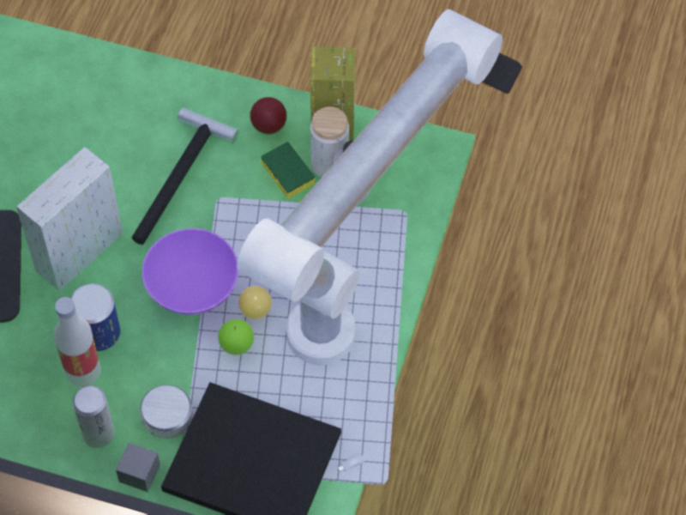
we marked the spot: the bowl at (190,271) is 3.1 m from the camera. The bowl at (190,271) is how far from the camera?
The stated value is 3.1 m.
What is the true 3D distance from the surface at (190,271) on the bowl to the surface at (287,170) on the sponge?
It comes to 0.25 m.
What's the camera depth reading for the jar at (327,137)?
Depth: 3.08 m.
